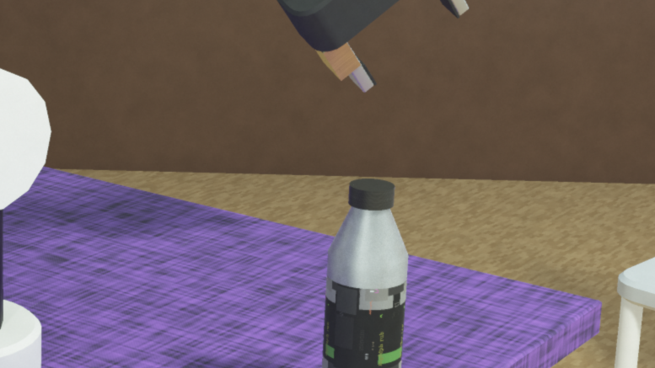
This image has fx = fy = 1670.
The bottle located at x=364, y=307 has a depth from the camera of 1.09m.
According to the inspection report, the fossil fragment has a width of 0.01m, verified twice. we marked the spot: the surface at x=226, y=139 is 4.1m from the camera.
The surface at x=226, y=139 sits 4.1m from the camera.
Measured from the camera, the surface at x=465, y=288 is 1.37m away.
